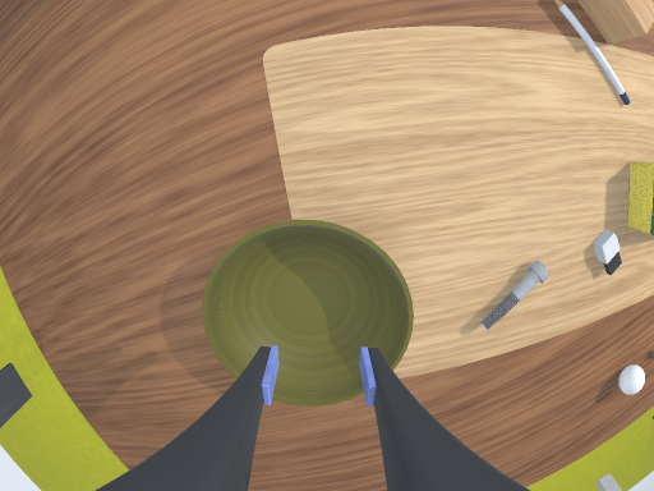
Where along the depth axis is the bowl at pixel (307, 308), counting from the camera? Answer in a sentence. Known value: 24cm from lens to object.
Seen from the camera, the bowl at pixel (307, 308) lies at a depth of 24cm.
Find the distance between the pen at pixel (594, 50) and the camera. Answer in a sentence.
In camera coordinates, the pen at pixel (594, 50) has a depth of 17.6cm.
